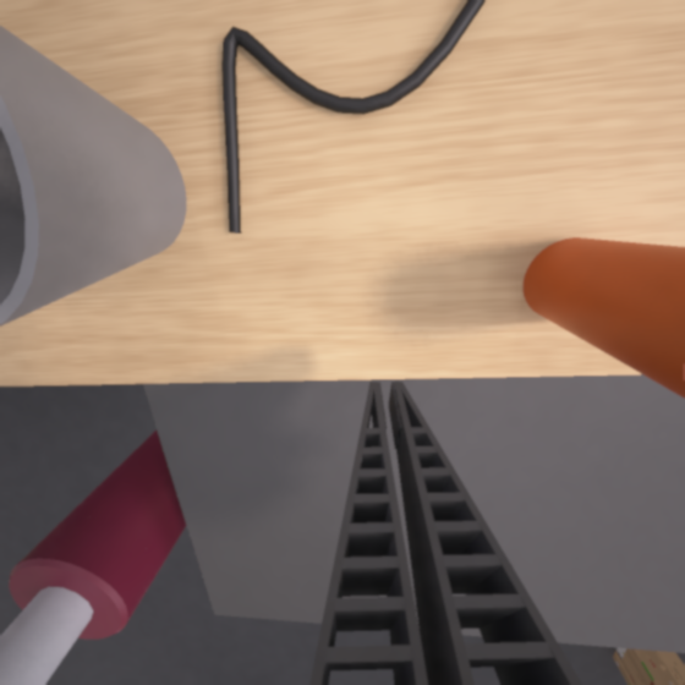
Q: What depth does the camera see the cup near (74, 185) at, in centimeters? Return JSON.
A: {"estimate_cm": 7.6}
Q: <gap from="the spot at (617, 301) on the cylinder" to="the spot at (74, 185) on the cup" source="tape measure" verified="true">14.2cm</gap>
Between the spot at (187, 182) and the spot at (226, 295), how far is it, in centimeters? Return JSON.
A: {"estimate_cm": 5}
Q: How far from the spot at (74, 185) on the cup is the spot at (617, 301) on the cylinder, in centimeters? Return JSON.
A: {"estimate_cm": 14.2}
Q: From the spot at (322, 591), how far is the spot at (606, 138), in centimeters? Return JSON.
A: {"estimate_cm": 30.5}
